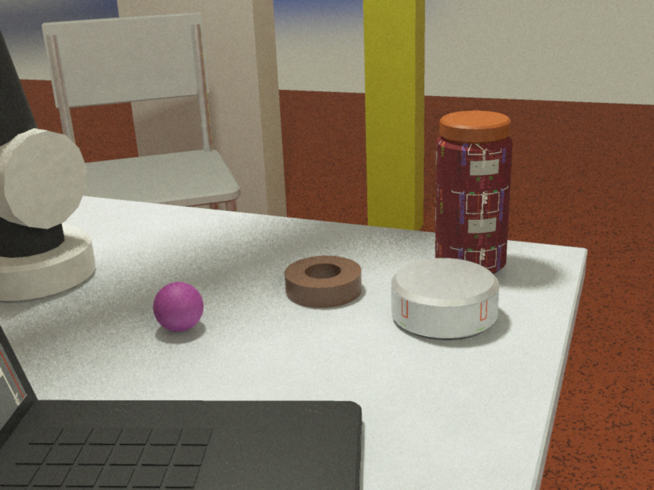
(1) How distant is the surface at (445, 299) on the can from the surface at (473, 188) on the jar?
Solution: ~0.121 metres
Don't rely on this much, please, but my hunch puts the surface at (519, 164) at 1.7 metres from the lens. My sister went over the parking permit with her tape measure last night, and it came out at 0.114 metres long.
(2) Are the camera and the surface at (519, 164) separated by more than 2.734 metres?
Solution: Yes
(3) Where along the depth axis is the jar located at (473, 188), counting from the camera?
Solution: ~0.657 metres
